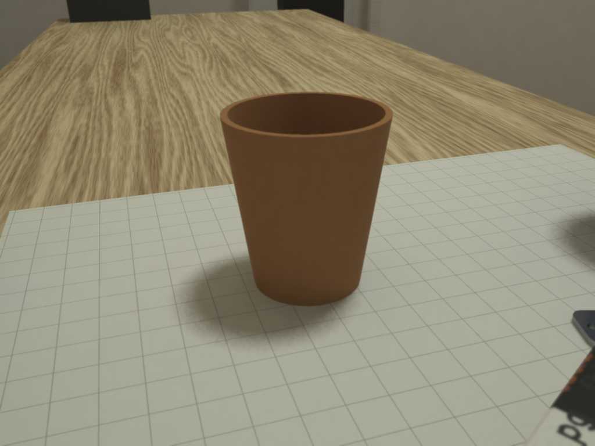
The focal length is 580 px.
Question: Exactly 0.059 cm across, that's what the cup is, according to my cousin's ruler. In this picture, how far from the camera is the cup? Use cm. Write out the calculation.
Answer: 0.059 cm can't be right, so I'll go by the picture.
True span ≈ 5.9 cm
Edge pixels: (237, 198), (376, 198)
Span in pixels = 376 − 237 = 139 px
Depth = focal length × true span / span in pixels = 580 × 5.9 / 139 = 24.6 cm
